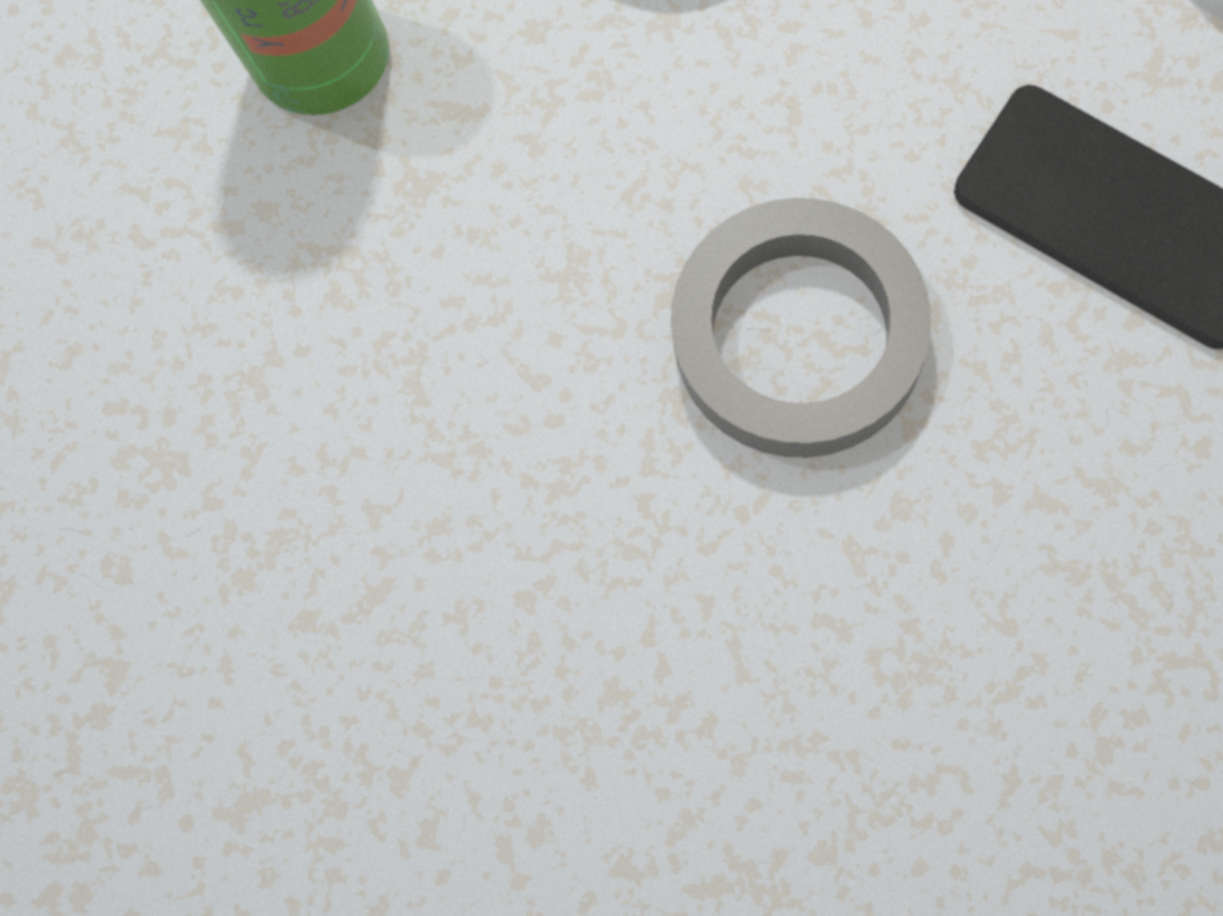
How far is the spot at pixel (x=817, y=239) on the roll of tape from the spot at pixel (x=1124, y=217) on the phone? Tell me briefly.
About 13.8 centimetres.
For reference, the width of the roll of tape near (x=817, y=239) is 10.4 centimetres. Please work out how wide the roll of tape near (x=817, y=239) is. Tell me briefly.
Using the given value, 10.4 centimetres.
